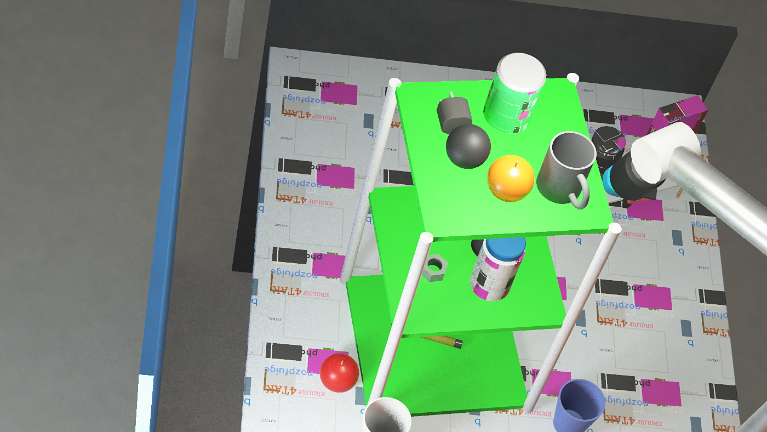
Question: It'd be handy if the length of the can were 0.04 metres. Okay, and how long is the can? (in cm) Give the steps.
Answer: Depth ≈ 245.3 cm
Edge pixels: (501, 132), (527, 54)
Span in the image = √((527 - 501)² + (132 - 54)²) = 82 px
Focal length ≈ 1640 px
Real span = depth × span in the image / focal length = 245.3 × 82 / 1640 = 12.3 cm
